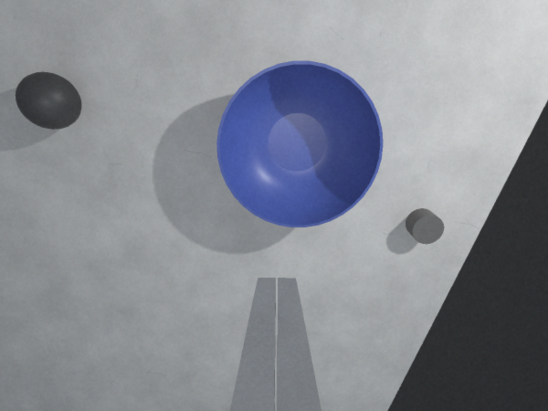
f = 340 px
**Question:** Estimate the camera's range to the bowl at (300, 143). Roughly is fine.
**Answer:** 15in

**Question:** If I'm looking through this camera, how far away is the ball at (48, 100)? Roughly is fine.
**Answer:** 13in

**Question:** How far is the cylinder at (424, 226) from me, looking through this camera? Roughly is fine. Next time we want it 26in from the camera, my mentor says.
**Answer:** 16in

